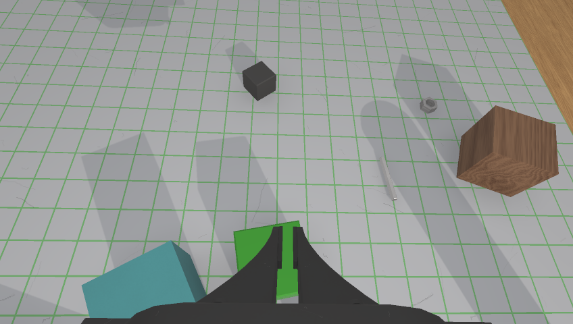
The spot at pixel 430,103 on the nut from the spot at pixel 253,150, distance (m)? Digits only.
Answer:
0.213
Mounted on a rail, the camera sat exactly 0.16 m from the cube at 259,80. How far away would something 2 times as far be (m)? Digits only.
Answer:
0.32
